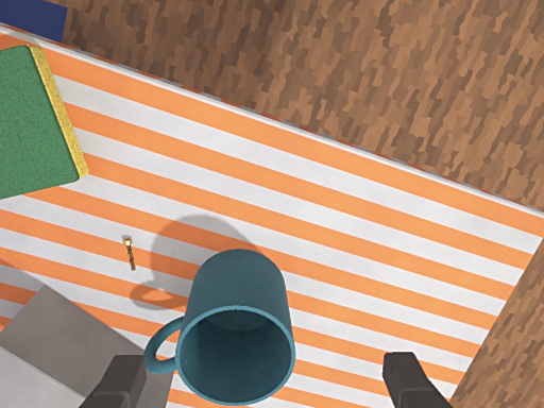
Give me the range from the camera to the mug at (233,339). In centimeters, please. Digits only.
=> 37.8
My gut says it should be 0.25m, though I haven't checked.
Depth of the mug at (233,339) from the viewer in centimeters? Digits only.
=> 37.8
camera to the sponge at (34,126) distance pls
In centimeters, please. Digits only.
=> 30.3
